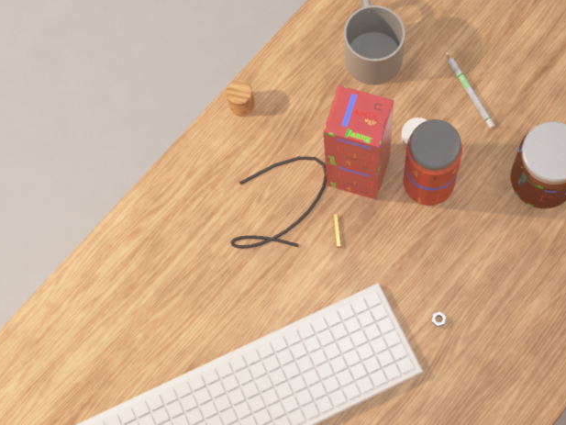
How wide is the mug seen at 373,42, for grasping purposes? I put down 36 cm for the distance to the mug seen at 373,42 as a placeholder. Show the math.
Distance ≈ 170.5 cm
Opposite edges: (344, 38), (404, 38)
Span in the image = 404 - 344 = 60 px
Focal length ≈ 1250 px
True span = distance * span in the image / focal length = 170.5 * 60 / 1250 = 8.2 cm
